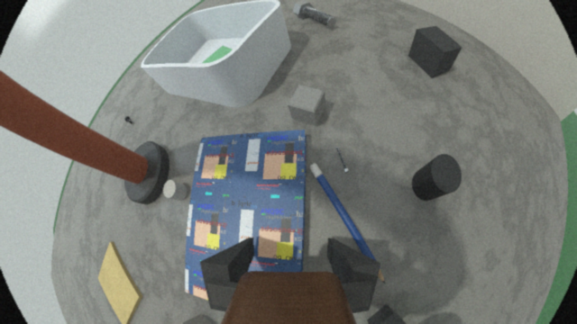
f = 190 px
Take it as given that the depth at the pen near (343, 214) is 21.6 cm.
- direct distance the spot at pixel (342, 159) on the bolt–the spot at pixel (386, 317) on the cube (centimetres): 21
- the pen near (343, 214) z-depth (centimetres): 21.6
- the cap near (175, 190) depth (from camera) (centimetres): 25.5
